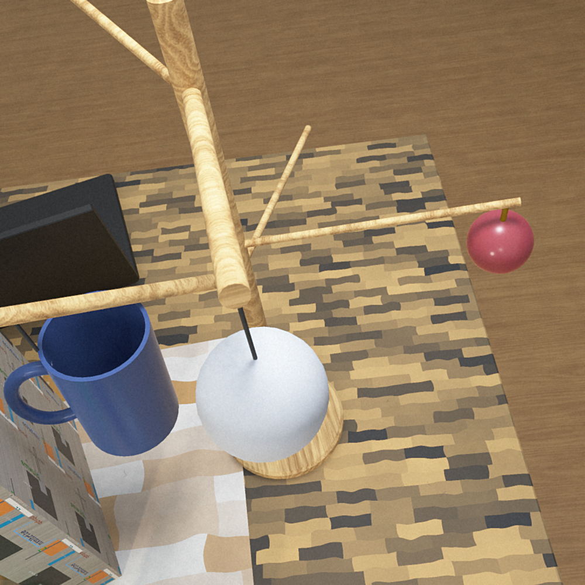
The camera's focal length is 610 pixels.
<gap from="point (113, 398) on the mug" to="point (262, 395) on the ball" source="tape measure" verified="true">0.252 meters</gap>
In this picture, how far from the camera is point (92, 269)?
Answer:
About 0.905 meters.
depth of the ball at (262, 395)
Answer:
About 0.297 meters.
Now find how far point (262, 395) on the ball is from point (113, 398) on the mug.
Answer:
0.252 meters.
